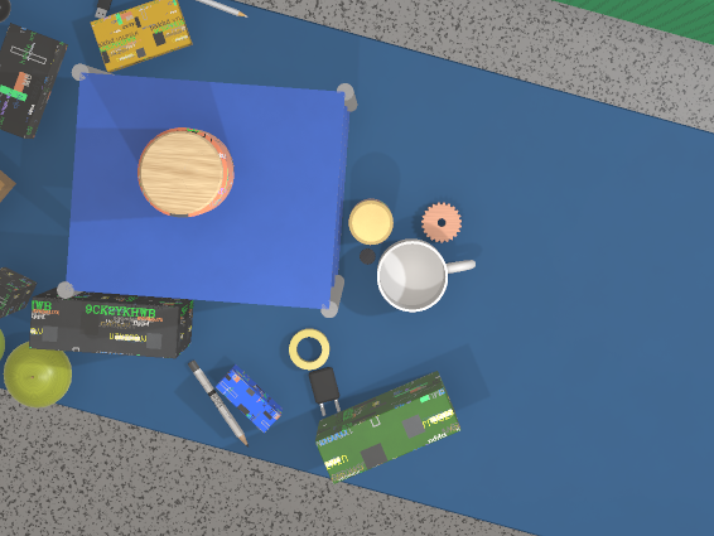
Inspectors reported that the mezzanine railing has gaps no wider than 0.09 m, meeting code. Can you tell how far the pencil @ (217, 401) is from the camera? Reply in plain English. Roughly 2.78 m from the viewpoint.
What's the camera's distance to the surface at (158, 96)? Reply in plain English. Estimated at 2.26 m.
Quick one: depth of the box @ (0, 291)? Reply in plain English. Around 2.59 m.
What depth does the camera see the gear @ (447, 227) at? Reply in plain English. The camera is 2.76 m from the gear @ (447, 227).
